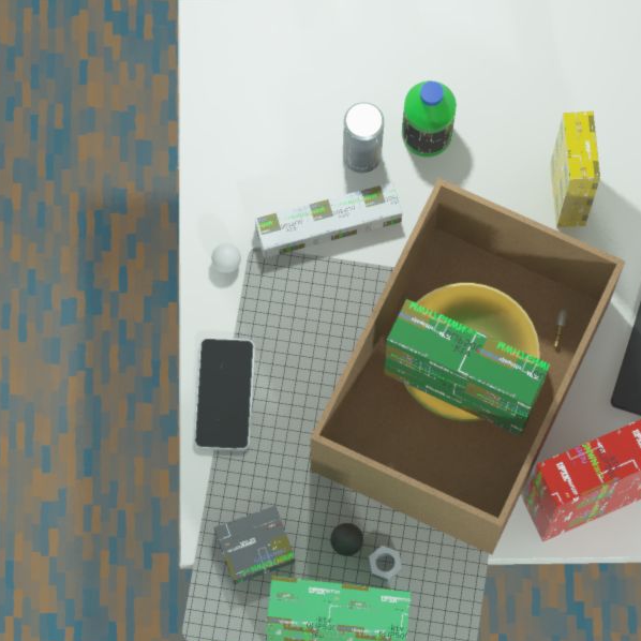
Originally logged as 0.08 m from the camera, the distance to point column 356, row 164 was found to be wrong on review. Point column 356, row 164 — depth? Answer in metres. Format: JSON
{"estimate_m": 3.52}
